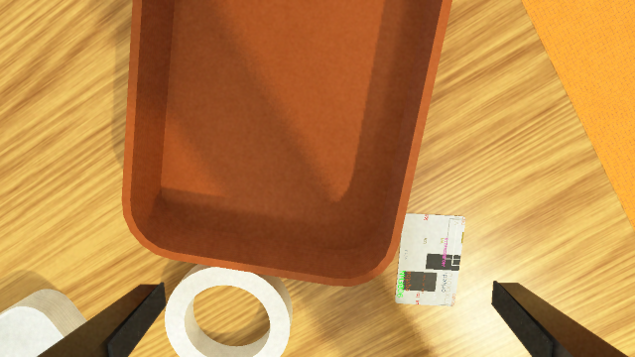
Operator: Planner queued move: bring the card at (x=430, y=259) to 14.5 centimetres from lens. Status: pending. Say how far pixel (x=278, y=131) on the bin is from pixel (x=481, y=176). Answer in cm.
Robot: 17.6 centimetres
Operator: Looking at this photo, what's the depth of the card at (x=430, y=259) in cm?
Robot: 36.6 centimetres
